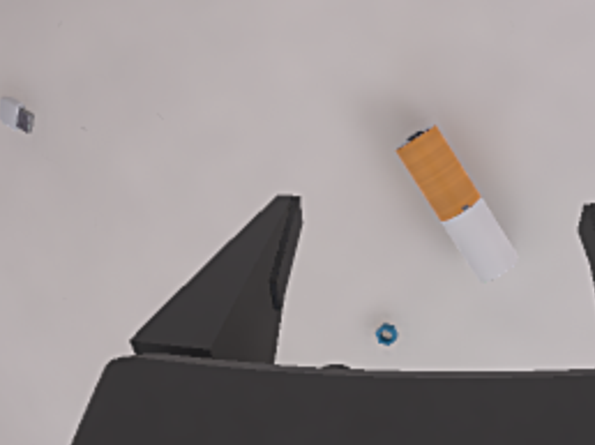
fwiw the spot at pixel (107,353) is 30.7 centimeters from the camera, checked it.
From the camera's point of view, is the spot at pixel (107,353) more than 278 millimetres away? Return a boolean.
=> True
